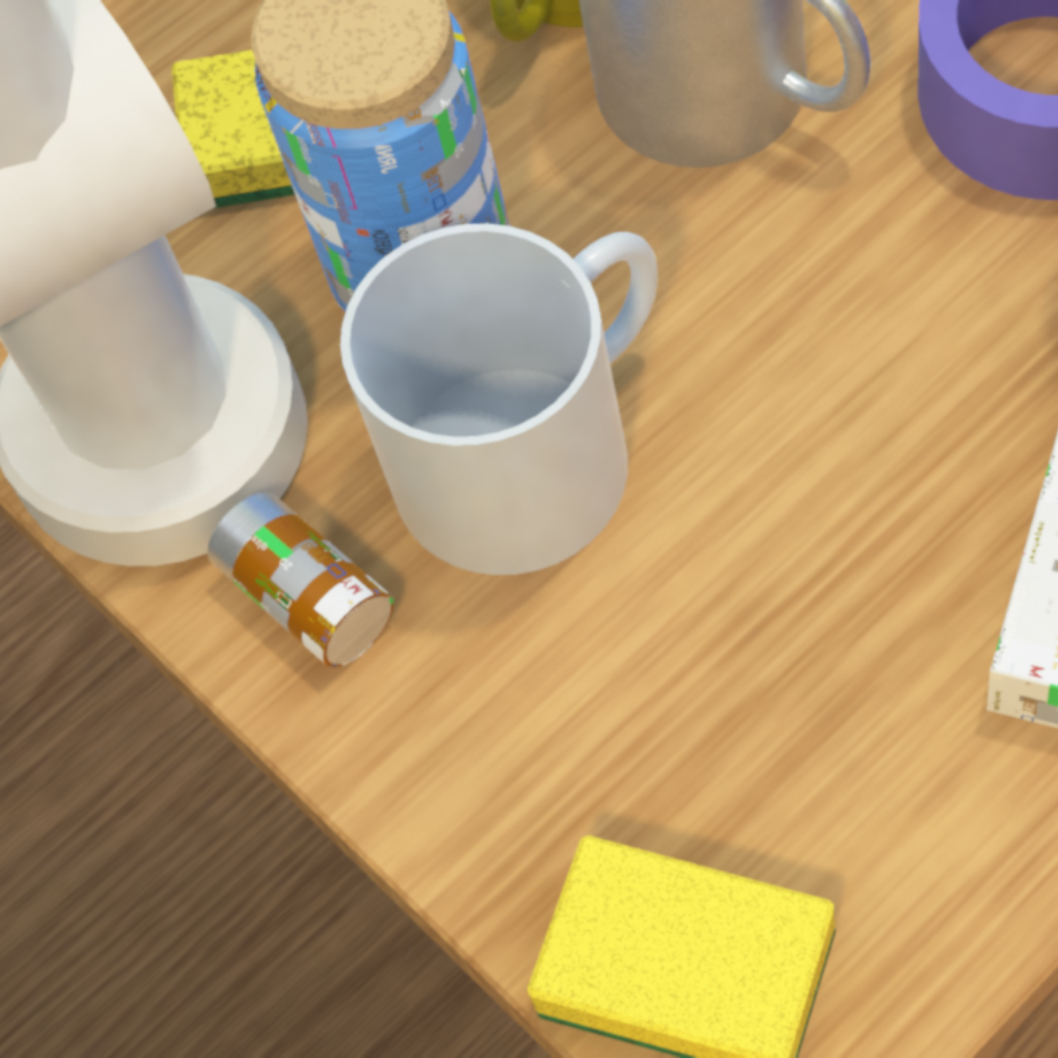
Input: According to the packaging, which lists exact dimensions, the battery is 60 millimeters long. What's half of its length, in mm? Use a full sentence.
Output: It works out to 30 millimeters.
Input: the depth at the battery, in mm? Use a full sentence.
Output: The battery sits 774 millimeters from the camera.
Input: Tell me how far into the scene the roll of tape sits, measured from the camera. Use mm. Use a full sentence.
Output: Along the camera's viewing axis, the roll of tape is 838 millimeters out.
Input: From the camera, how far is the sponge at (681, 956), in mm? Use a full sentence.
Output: Along the camera's viewing axis, the sponge at (681, 956) is 724 millimeters out.
